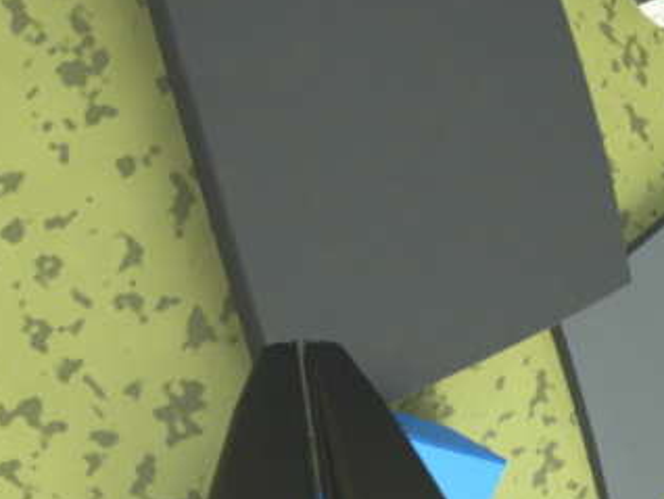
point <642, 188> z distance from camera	19 centimetres.
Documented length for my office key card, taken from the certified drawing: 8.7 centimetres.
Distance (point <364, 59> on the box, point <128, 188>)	6 centimetres.
